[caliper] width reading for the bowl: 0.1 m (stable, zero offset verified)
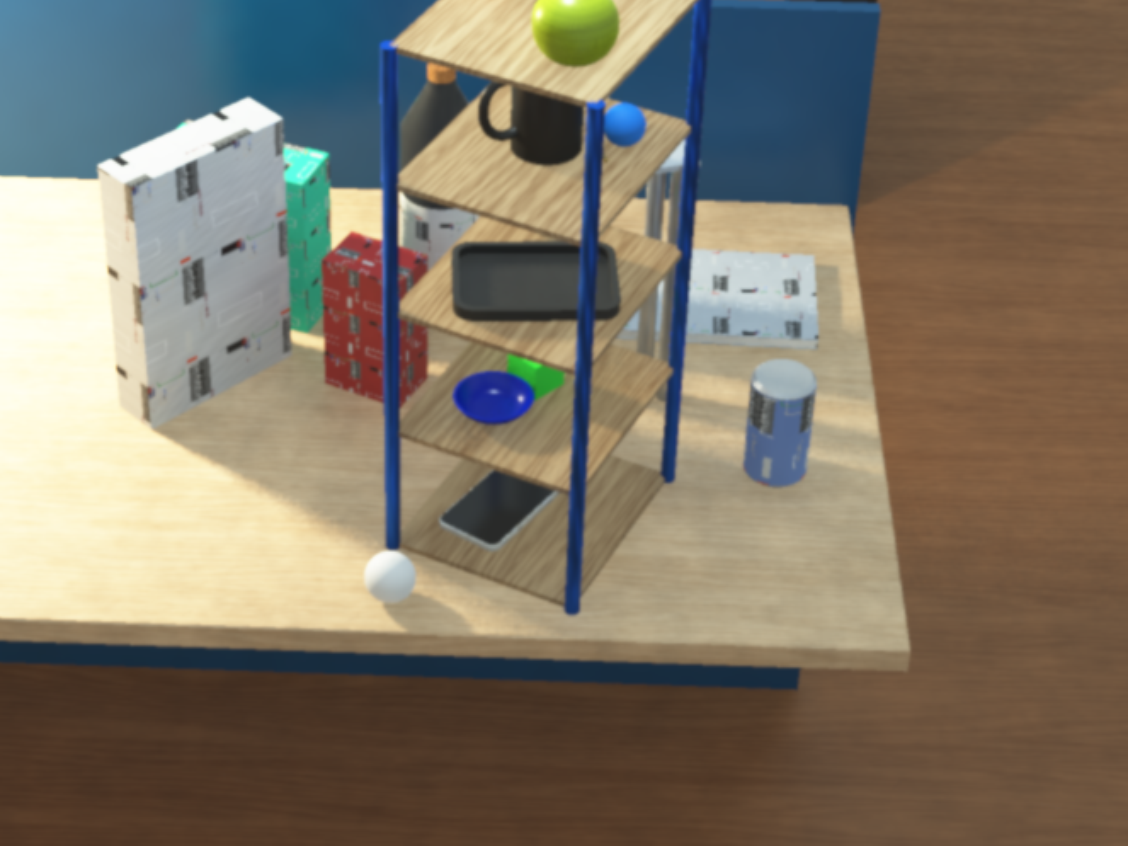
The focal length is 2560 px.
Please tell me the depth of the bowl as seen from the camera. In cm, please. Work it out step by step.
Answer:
Actual size = 10.0 cm (your figure)
Endpoints: (453, 398), (533, 398)
Size in pixels = 533 − 453 = 80 px
Distance = focal length × actual size ÷ size in pixels = 2560 × 10.0 ÷ 80 = 320.0 cm
